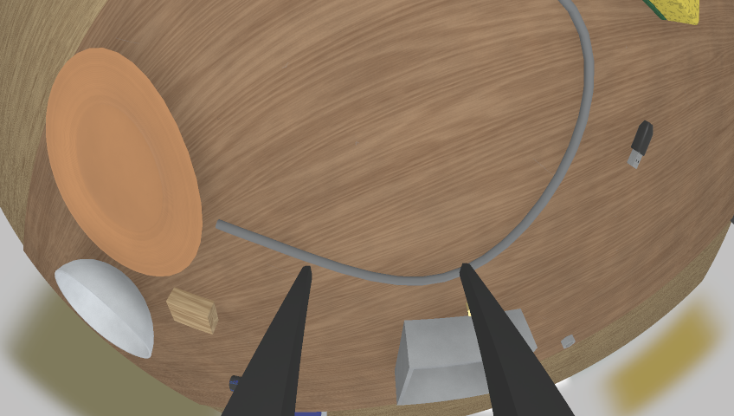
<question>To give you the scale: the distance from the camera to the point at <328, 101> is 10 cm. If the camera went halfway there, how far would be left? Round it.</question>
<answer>5 cm.</answer>
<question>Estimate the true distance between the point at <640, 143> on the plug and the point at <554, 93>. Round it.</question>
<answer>Approximately 7 cm.</answer>
